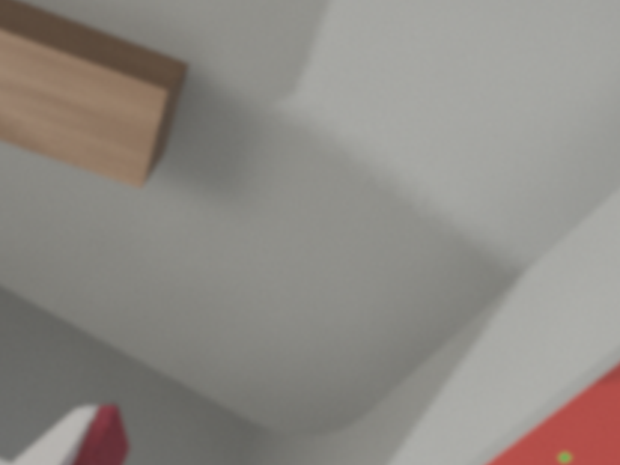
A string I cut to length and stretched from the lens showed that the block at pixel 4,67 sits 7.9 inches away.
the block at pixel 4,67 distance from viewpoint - 7.9 inches
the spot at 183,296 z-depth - 10.4 inches
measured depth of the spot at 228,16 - 8 inches
